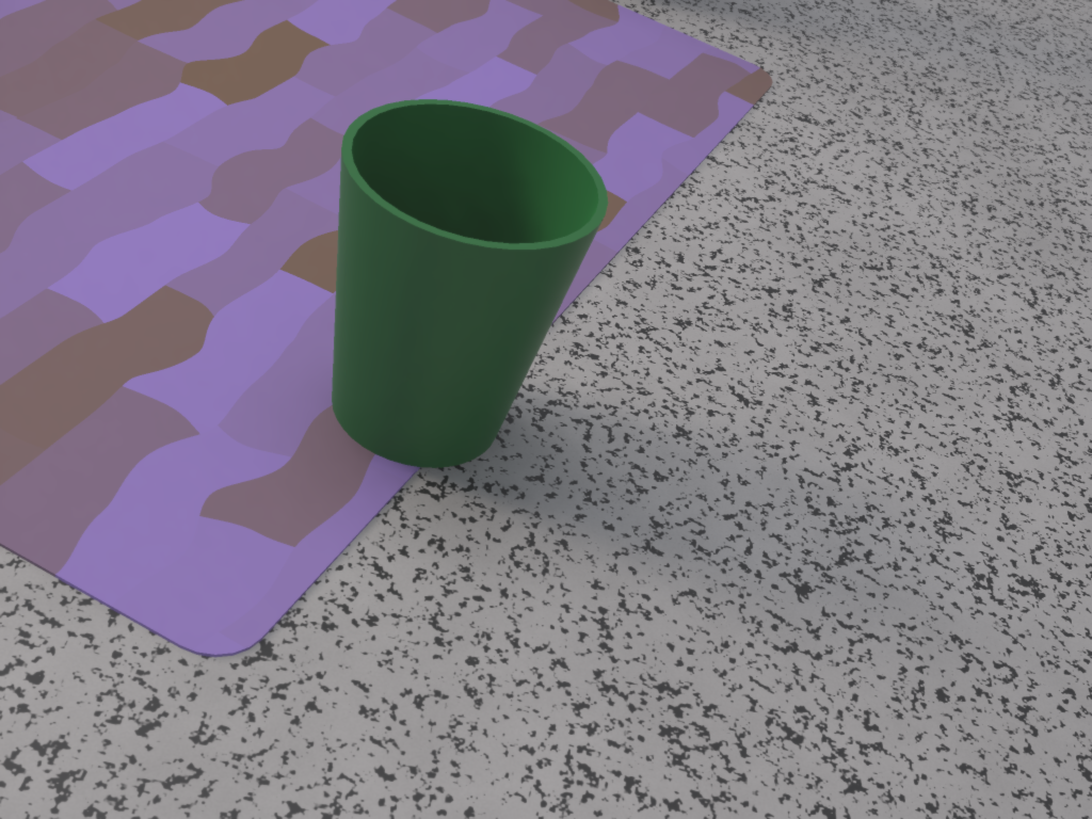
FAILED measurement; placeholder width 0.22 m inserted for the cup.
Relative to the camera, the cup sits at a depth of 0.44 m.
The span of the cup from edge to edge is 0.071 m.
